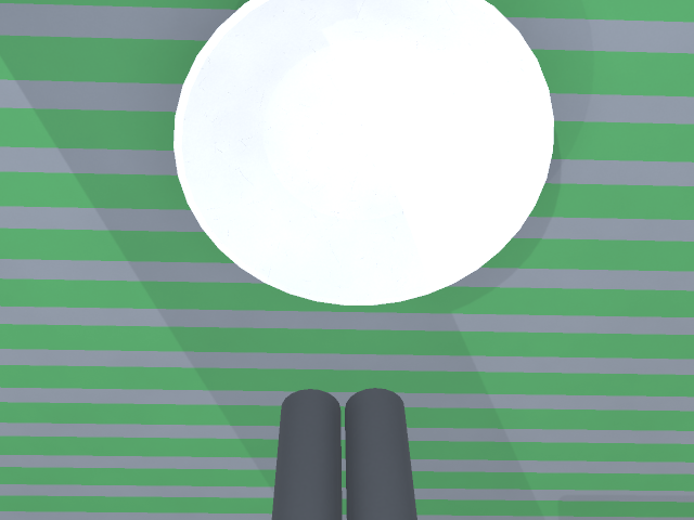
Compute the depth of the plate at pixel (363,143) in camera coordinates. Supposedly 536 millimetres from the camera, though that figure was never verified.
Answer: Along the camera's viewing axis, the plate at pixel (363,143) is 271 millimetres out.
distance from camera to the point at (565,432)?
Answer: The distance between the lens and the point at (565,432) is 388 millimetres.
